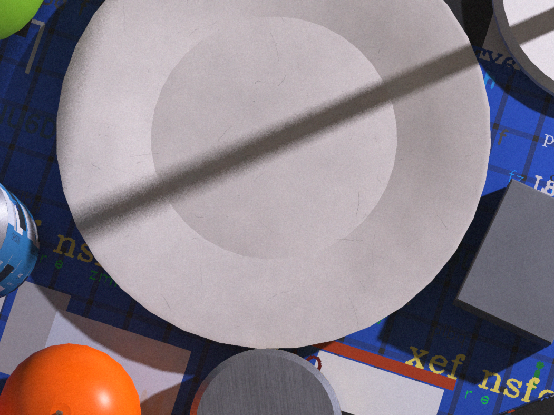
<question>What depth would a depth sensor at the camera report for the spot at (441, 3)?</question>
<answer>roughly 1145 mm</answer>
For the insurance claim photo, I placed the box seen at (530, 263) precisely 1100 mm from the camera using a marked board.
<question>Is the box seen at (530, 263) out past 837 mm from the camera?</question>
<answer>yes</answer>
